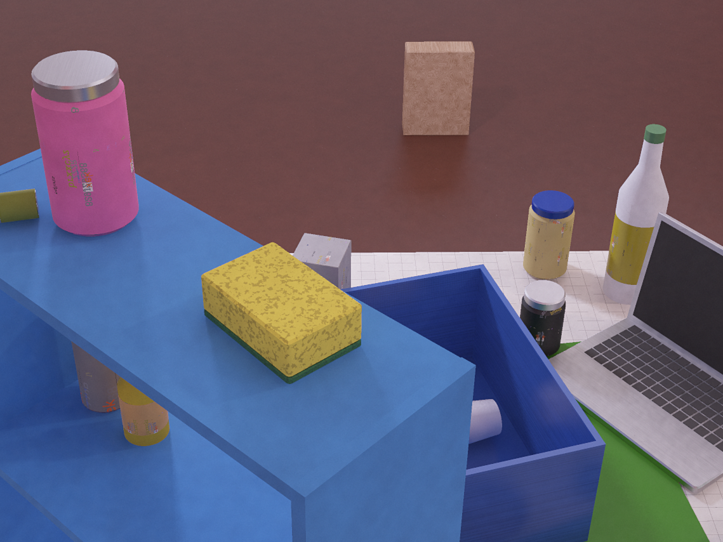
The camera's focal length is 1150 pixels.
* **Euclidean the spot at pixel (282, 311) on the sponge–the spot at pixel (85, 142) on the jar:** 0.229 m
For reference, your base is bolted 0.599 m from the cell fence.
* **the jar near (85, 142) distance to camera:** 0.926 m
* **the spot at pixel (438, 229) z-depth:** 3.378 m
